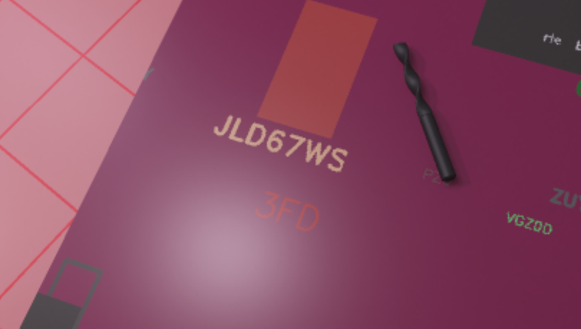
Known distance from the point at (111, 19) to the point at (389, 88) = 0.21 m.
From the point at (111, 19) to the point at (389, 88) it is 0.21 m.
